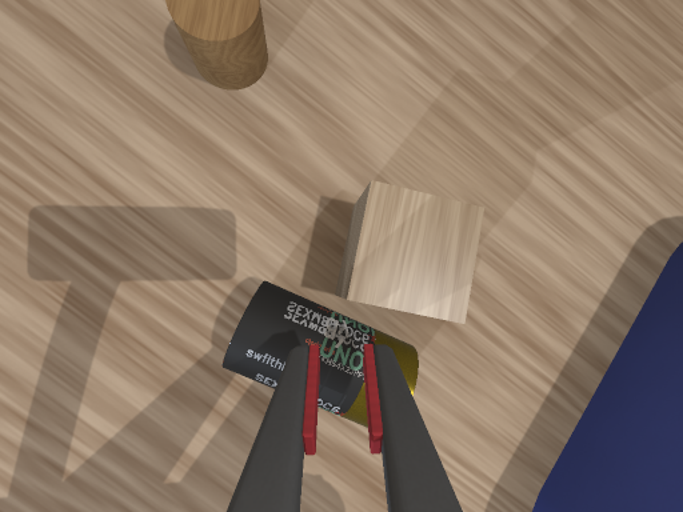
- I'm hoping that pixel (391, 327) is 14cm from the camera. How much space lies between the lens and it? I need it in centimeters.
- 14.4 centimetres
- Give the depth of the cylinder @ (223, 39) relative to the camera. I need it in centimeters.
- 11.5 centimetres
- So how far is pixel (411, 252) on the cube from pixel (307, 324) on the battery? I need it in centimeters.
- 4.1 centimetres
